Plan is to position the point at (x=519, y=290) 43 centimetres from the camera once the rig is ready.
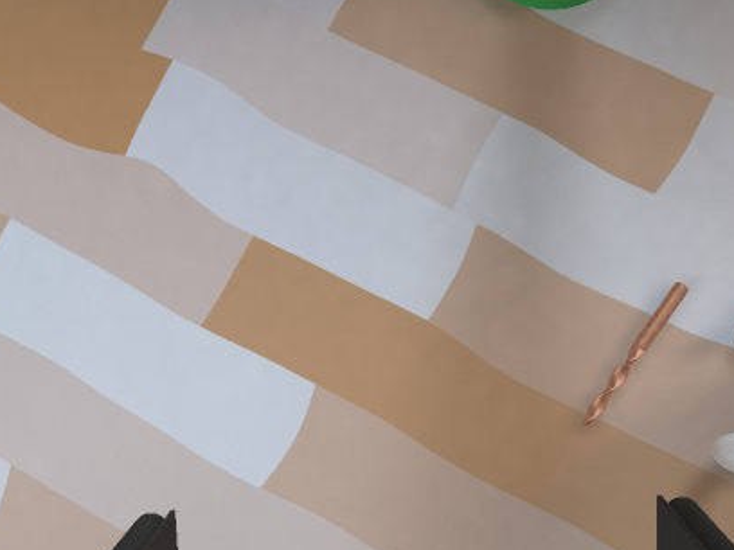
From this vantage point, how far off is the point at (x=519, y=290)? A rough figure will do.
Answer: 33 centimetres
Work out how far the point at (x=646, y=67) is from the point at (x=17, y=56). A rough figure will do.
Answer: 35 centimetres
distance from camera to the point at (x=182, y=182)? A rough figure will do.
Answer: 36 centimetres
